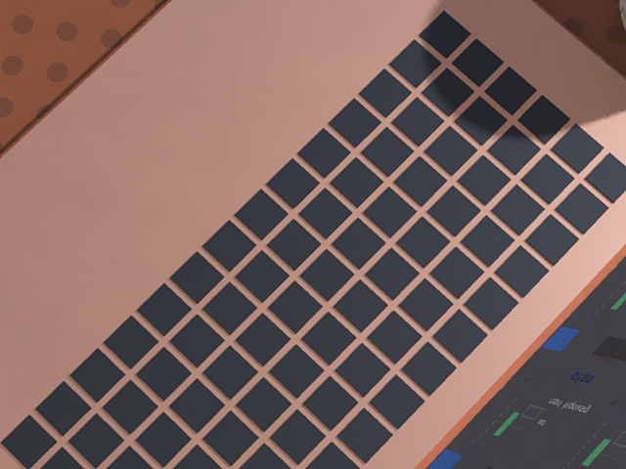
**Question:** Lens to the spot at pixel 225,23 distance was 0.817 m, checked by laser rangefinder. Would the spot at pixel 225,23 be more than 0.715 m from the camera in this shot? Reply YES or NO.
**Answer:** YES

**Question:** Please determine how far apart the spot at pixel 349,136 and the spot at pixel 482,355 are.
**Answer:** approximately 0.128 m

